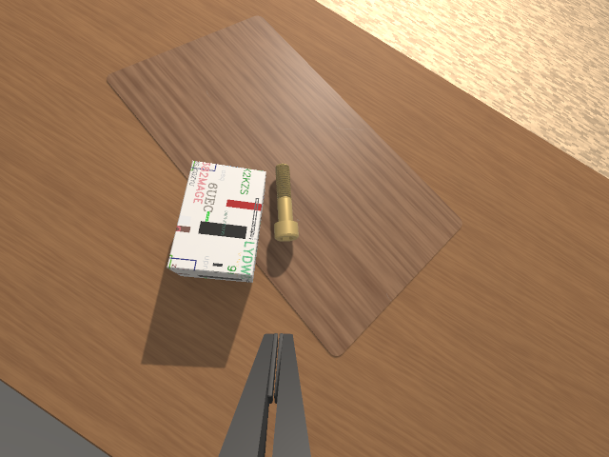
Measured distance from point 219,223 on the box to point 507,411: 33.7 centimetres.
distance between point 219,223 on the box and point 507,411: 33.7 centimetres.
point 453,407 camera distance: 26.1 centimetres.
